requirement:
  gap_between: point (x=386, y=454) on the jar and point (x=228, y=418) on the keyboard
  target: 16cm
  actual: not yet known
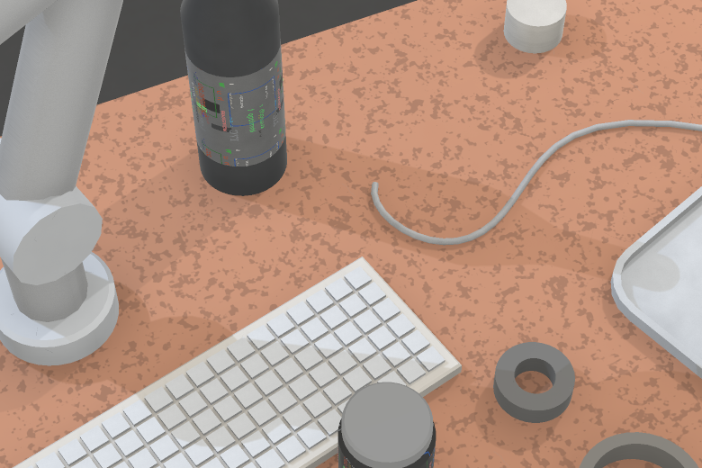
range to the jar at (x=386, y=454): 105.4cm.
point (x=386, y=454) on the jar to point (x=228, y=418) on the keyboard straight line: 16.3cm.
